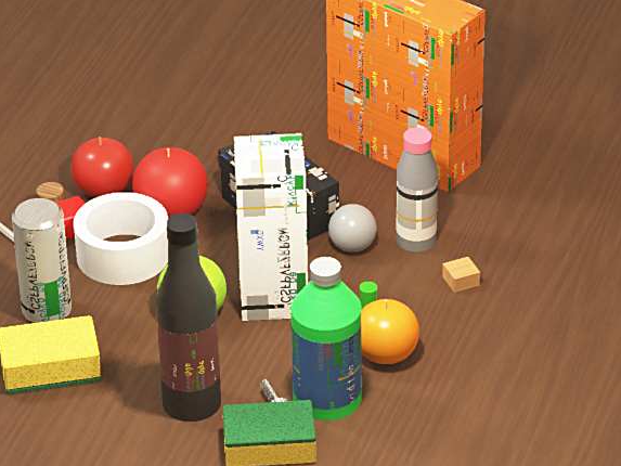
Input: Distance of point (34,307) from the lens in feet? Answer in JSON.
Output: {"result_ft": 8.9}
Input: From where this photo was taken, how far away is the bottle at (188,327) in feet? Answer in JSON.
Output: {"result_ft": 8.3}
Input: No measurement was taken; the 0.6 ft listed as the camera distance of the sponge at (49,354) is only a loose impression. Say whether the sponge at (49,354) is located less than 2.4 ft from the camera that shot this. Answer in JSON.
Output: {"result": false}
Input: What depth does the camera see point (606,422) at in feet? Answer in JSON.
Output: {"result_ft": 8.6}
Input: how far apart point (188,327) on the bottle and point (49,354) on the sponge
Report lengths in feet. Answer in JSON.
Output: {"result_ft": 0.6}
